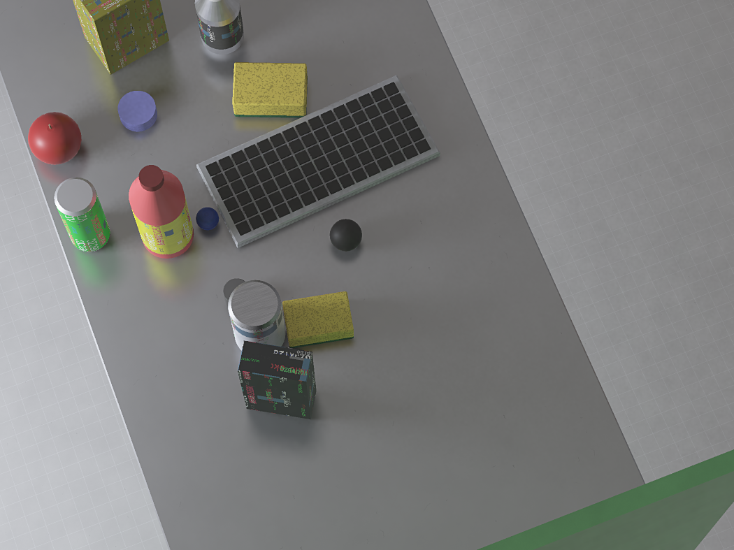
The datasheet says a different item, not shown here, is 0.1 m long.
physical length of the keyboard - 0.3 m
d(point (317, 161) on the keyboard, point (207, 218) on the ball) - 0.17 m
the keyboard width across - 0.13 m
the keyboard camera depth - 2.43 m
